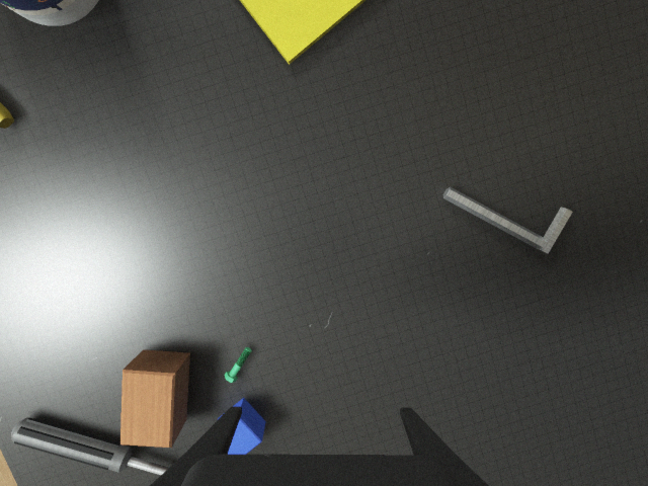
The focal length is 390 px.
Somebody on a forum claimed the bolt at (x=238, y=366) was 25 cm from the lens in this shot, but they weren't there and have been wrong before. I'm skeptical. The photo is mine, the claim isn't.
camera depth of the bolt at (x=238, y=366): 26.4 cm.
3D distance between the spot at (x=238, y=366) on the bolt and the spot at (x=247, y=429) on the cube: 4 cm.
